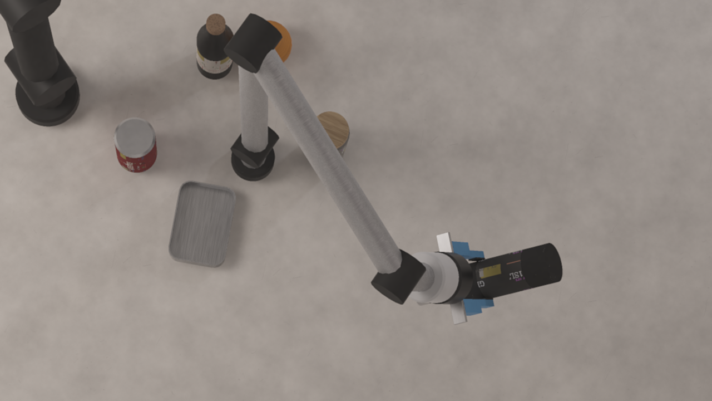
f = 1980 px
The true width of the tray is 0.09 metres.
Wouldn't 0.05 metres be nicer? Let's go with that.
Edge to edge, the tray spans 0.09 metres.
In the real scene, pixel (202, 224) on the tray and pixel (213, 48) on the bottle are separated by 0.3 metres, point to point.
